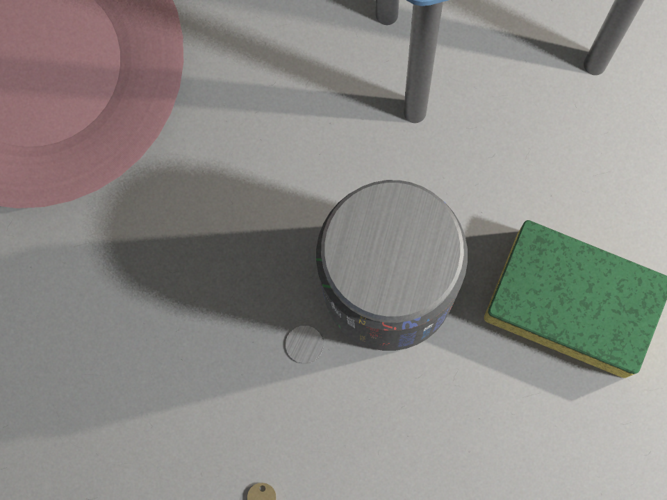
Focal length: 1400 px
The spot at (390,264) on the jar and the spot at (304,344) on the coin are 156 mm apart.
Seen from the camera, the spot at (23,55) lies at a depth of 942 mm.
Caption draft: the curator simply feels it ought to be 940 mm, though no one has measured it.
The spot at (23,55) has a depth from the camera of 942 mm.
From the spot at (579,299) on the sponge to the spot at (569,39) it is 185 mm.
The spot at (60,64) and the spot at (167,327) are 191 mm apart.
